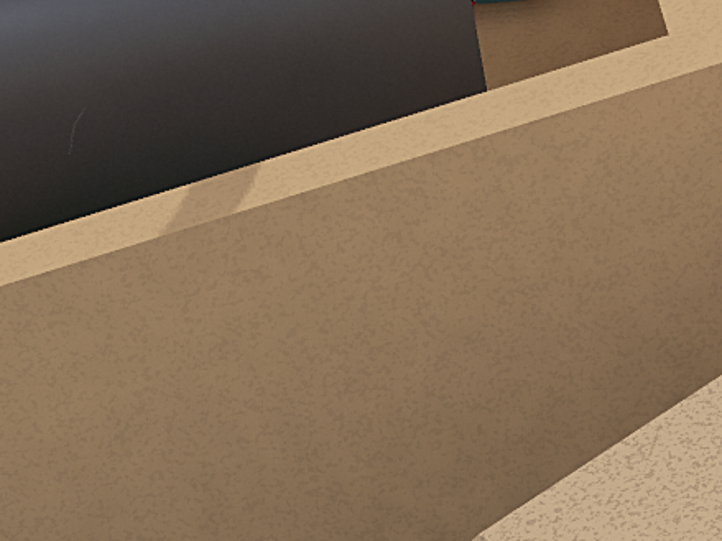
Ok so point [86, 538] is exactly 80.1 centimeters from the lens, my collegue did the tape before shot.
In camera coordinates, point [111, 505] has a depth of 79.8 centimeters.
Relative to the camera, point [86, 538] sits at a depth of 80.1 centimeters.
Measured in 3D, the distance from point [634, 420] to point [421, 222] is 5.9 centimeters.
